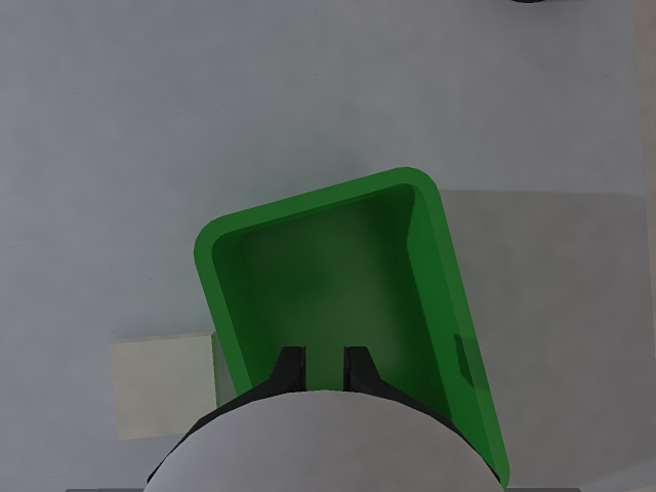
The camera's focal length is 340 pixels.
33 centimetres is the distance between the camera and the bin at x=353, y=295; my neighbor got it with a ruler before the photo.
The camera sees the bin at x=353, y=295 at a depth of 33 centimetres.
